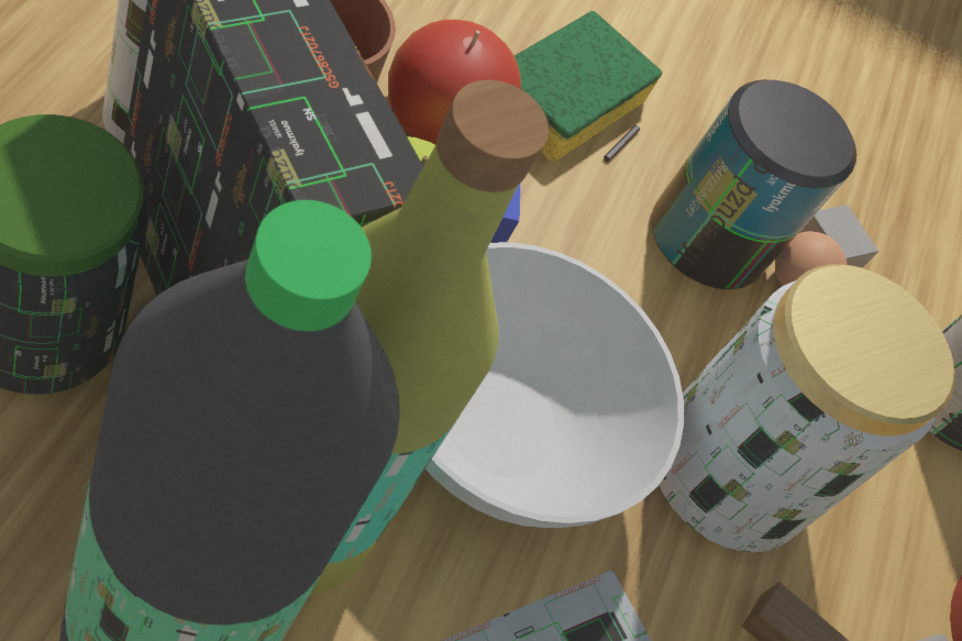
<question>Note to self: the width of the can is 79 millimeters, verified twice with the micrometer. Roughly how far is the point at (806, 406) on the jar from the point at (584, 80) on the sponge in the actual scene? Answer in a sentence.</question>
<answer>Between the point at (806, 406) on the jar and the point at (584, 80) on the sponge, the distance is 312 millimeters.</answer>
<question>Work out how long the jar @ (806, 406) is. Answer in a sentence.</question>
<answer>The true length of the jar @ (806, 406), not its pixel size, is 173 millimeters.</answer>
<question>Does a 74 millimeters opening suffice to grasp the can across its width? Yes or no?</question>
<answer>no</answer>
